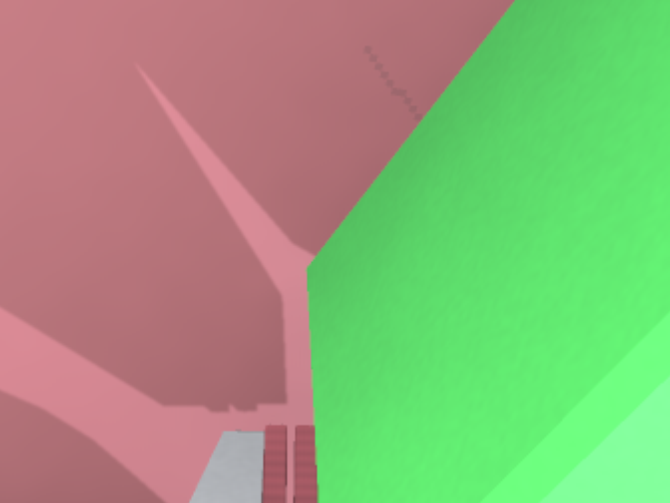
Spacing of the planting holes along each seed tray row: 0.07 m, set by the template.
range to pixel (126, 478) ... 0.114 m.
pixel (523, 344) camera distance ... 0.065 m.
